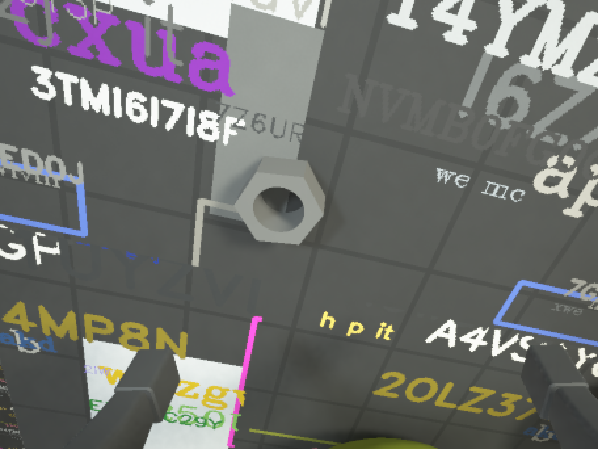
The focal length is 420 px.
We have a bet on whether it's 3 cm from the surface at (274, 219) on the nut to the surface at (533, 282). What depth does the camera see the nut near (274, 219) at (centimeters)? 15 cm
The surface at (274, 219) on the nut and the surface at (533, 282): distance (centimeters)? 10.8 cm
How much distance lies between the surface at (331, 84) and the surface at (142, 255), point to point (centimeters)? 10 cm
